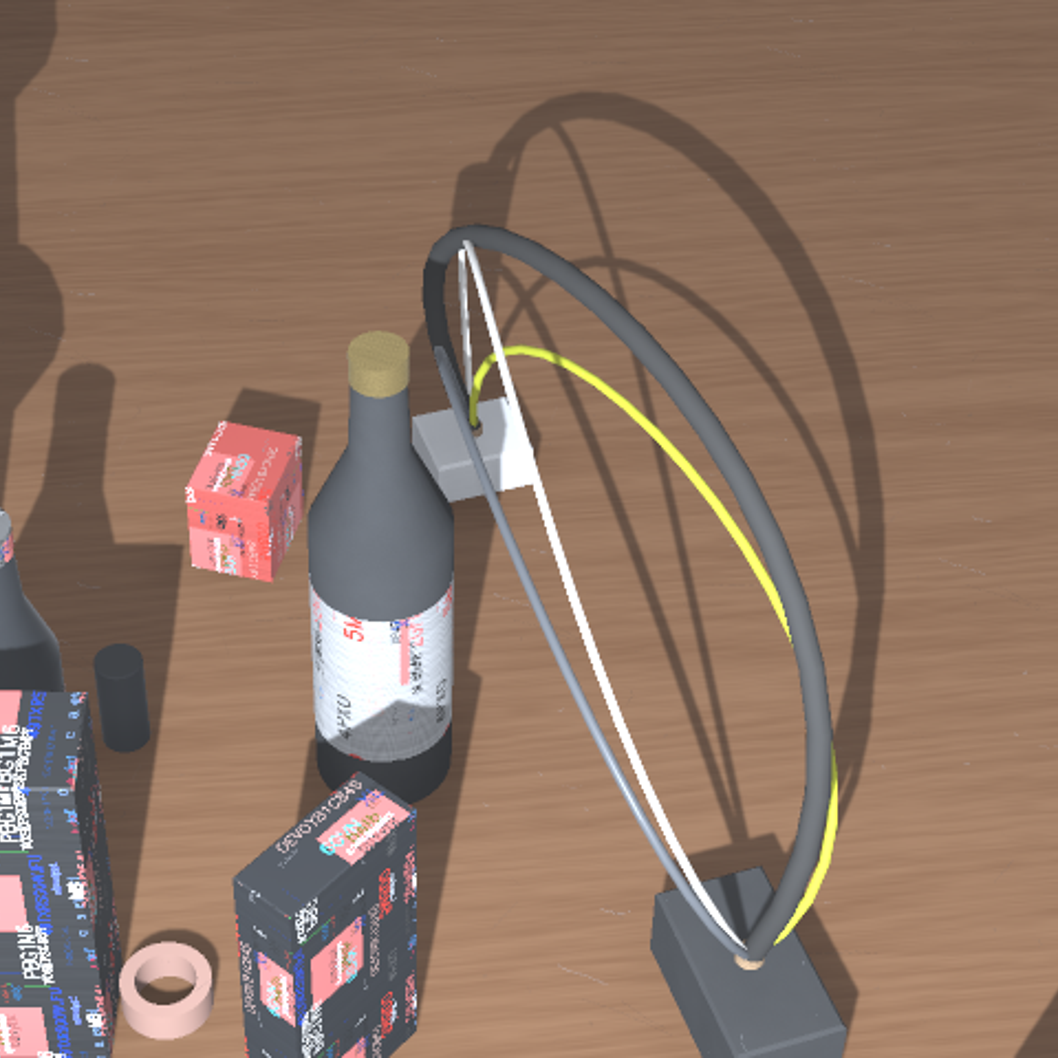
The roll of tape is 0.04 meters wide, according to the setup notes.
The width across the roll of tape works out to 0.04 meters.
